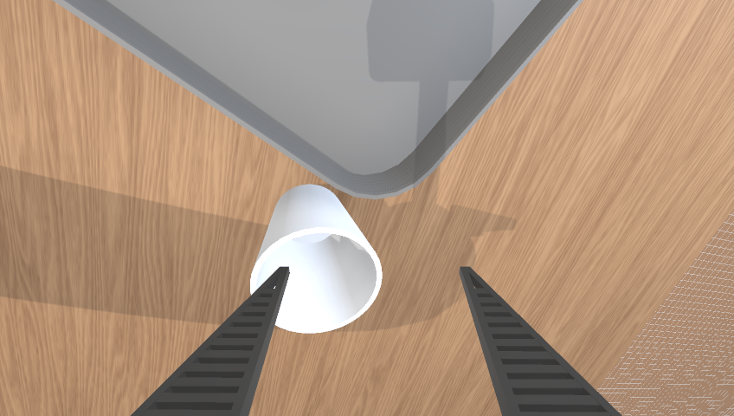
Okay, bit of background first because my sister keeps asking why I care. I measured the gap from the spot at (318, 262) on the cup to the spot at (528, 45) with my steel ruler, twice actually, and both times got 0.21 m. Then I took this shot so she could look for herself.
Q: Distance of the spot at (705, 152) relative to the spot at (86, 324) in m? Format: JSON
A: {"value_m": 0.579}
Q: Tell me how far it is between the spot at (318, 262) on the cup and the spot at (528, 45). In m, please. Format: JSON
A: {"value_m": 0.21}
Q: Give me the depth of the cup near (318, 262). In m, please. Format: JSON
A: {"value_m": 0.28}
